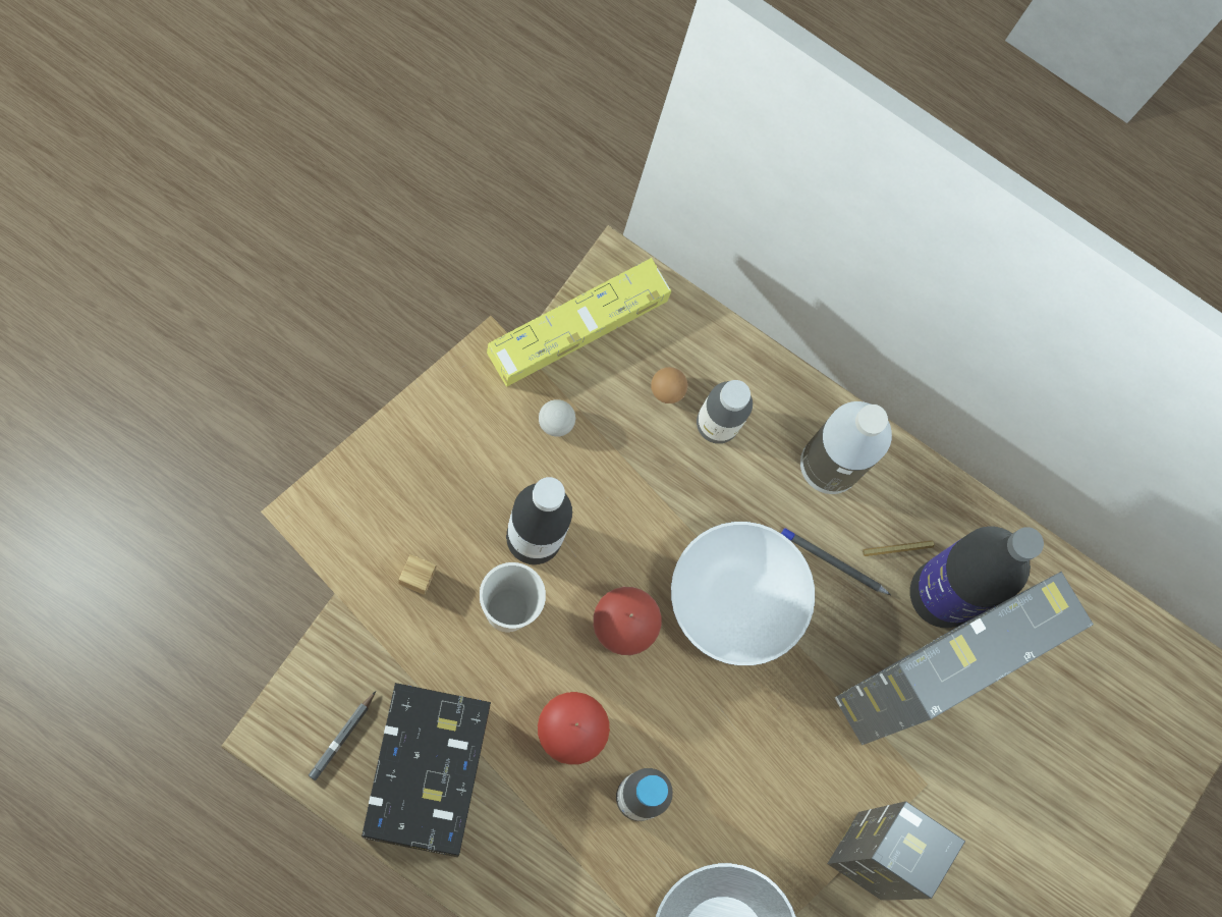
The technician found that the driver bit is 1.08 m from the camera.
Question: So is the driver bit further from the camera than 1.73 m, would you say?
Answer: Nope.

